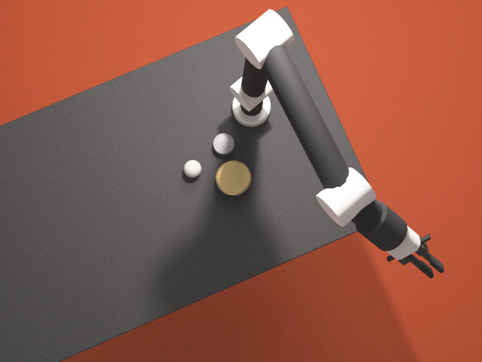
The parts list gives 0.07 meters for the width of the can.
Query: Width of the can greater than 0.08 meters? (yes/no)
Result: No.
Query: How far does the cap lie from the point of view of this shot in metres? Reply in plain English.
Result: It's 1.57 meters away.
